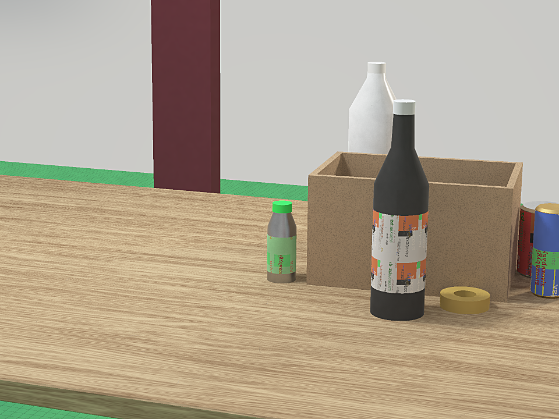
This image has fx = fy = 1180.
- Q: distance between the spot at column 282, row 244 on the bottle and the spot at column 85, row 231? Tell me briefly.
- approx 0.46 m
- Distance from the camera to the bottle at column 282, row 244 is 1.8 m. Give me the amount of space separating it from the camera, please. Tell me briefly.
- The depth is 1.8 m.
